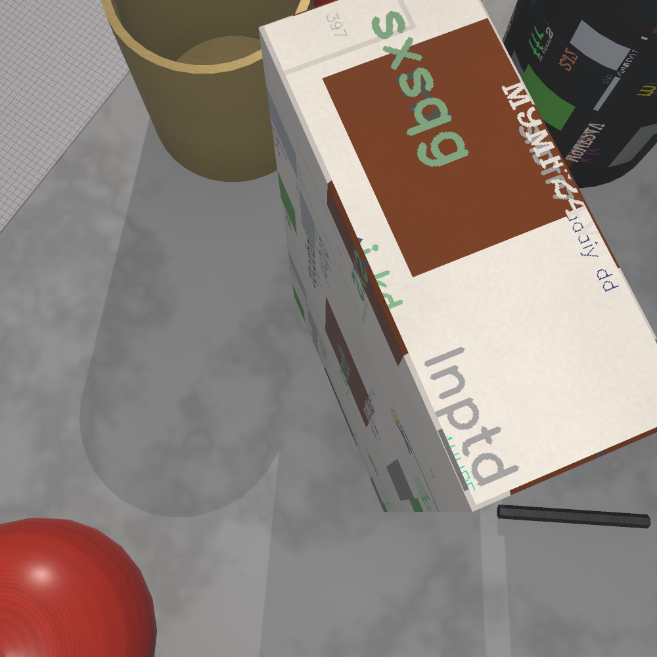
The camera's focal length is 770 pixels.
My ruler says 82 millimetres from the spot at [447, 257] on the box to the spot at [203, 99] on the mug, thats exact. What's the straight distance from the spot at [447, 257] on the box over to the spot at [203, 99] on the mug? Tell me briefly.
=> Straight line: 82 millimetres.
